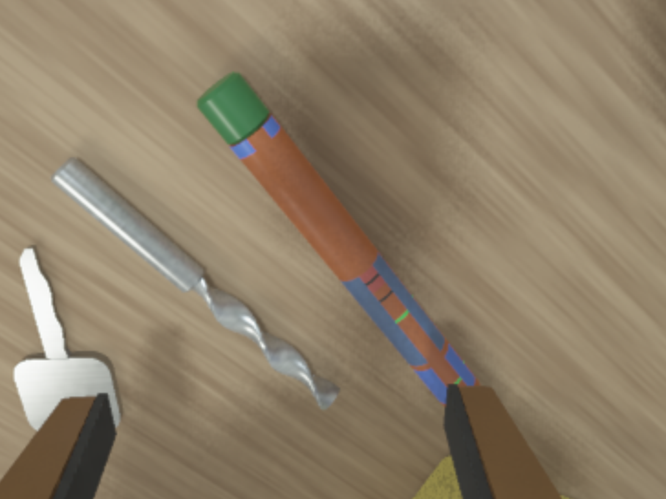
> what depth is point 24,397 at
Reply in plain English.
17.8 centimetres.
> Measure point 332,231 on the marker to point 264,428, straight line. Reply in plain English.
My estimate is 7.5 centimetres.
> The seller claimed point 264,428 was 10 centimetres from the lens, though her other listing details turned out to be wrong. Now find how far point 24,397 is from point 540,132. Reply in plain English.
Looks like 15.6 centimetres.
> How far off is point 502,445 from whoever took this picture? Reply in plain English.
Maybe 10.6 centimetres.
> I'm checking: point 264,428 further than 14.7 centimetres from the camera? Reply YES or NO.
YES
